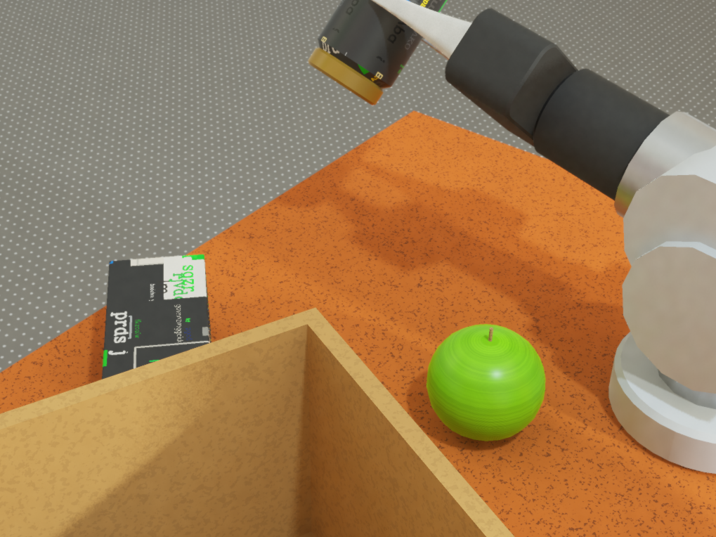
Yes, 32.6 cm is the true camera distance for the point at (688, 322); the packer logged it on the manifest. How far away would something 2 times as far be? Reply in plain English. It works out to 65.2 cm.
